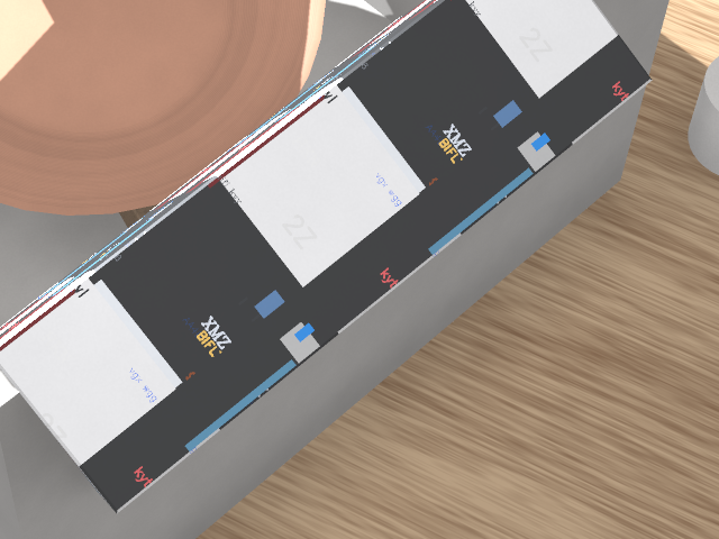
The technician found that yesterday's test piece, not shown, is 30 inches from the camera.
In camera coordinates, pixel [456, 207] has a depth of 20.9 inches.
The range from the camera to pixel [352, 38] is 31.5 inches.
